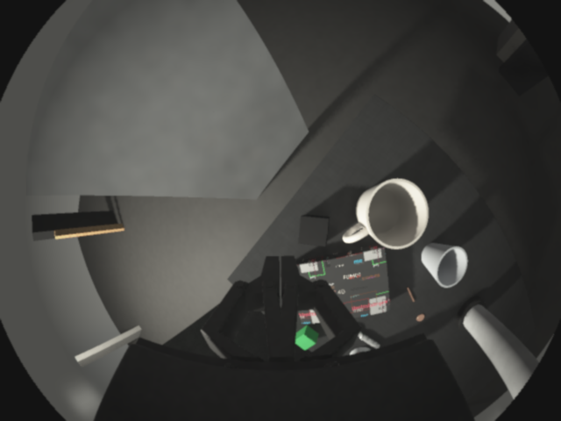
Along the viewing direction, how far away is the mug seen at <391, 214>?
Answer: 29.3 cm.
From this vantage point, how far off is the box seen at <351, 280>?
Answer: 29.1 cm.
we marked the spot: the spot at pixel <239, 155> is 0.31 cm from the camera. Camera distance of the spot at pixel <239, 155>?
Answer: That 0.31 cm doesn't fit this picture. I'd estimate 70 cm.
